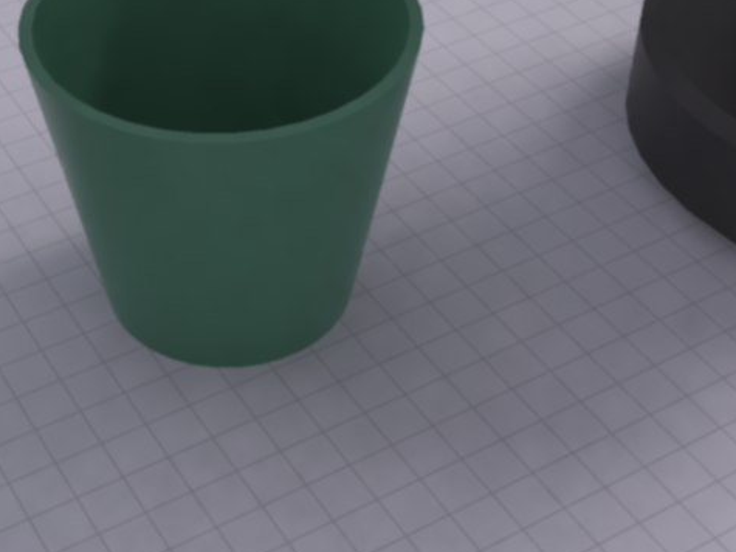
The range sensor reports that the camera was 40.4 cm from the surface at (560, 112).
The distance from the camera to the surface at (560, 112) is 40.4 cm.
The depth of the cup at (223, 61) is 34.9 cm.
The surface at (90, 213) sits 30.7 cm from the camera.
